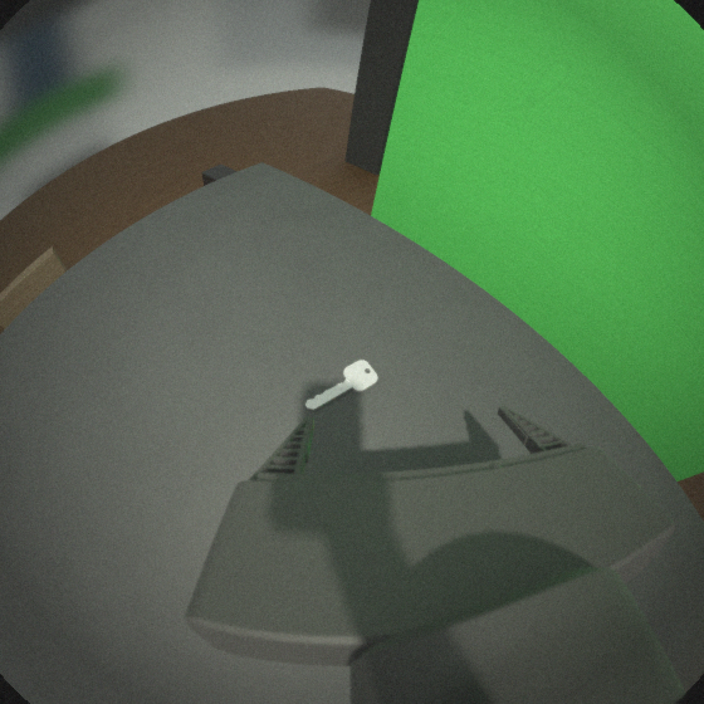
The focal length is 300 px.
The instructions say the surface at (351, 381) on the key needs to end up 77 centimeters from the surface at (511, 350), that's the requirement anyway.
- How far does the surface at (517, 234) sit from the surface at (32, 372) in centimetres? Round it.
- 75 centimeters.
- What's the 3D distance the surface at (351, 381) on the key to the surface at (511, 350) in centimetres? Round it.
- 14 centimeters.
